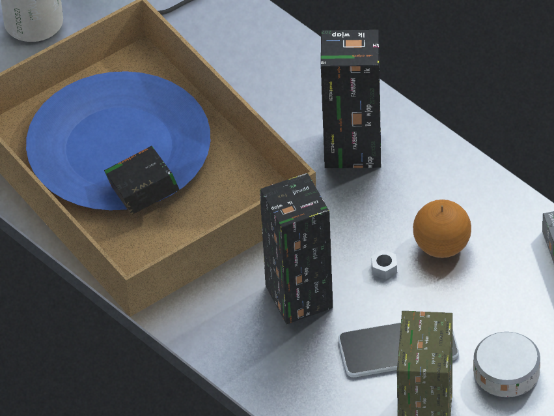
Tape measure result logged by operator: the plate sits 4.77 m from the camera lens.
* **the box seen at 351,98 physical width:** 0.08 m.
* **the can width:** 0.08 m.
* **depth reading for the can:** 4.48 m.
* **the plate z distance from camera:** 4.77 m.
